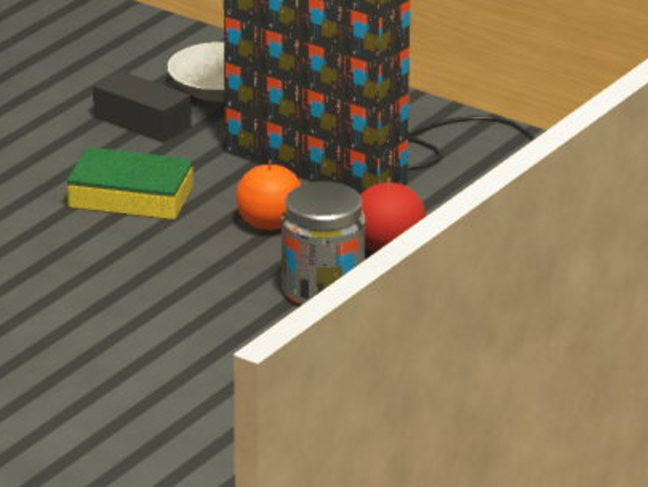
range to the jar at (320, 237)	3.5 m
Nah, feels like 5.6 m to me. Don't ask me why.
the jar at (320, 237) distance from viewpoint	3.5 m
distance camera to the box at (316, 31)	3.6 m
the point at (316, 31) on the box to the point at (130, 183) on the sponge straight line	0.2 m
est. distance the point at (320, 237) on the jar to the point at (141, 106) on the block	0.4 m
